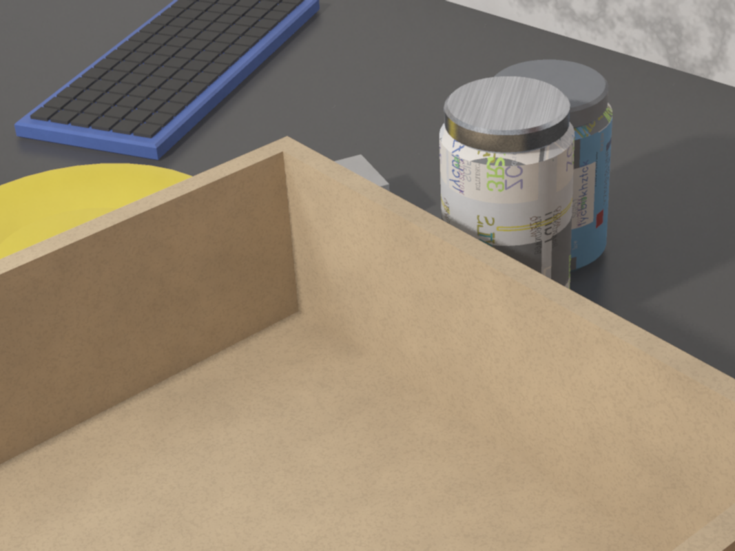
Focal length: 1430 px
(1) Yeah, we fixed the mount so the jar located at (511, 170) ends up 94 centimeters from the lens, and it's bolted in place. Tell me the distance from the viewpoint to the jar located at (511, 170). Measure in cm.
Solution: 94 centimeters
